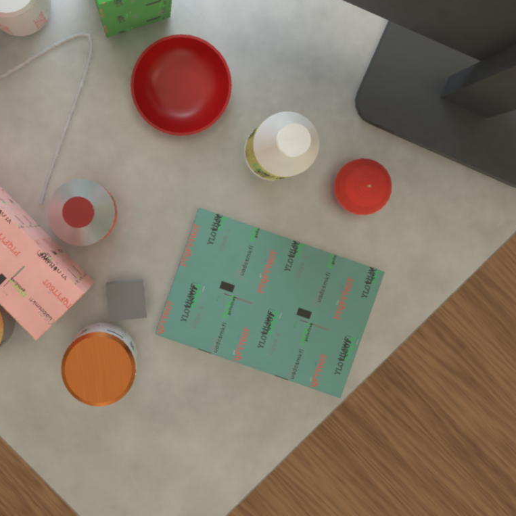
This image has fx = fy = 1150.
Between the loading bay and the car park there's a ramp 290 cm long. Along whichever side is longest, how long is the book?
20.9 cm
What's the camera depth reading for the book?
122.2 cm
